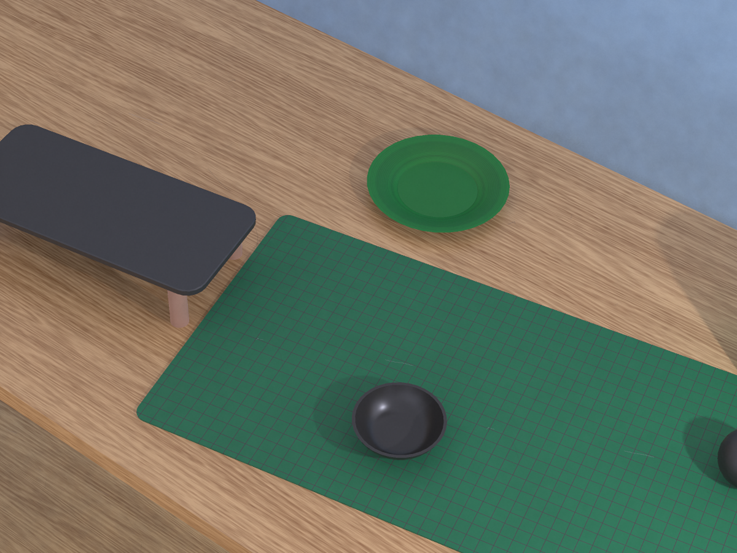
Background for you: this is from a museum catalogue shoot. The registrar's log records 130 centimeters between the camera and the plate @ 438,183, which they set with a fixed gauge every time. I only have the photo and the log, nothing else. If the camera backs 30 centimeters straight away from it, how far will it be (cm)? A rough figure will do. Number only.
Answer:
160
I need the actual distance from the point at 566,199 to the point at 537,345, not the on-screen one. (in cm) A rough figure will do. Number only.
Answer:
17
